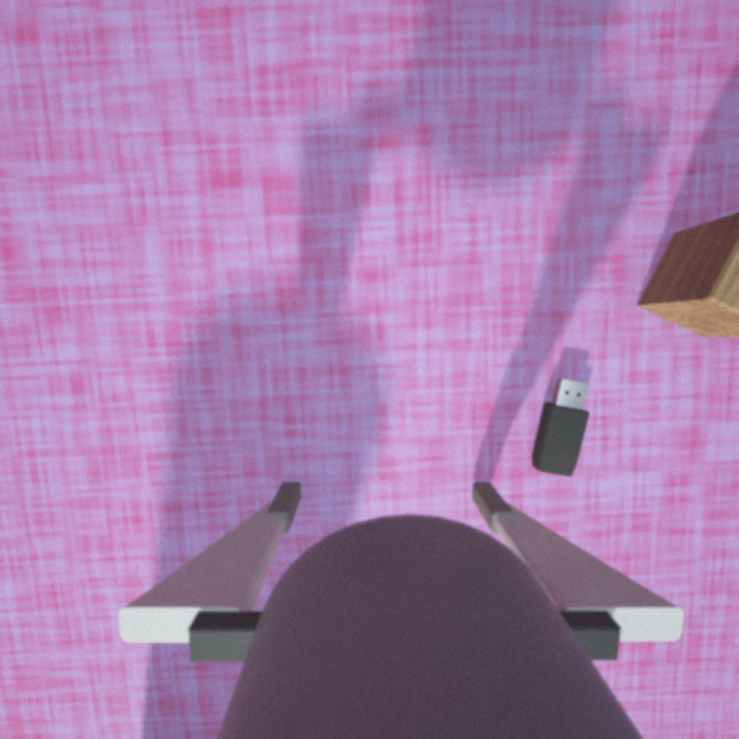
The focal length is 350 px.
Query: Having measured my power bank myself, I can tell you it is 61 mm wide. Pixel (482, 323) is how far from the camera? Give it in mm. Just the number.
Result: 158
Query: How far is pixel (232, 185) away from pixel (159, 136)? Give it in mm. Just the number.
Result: 36
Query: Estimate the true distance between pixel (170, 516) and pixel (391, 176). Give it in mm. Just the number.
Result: 184
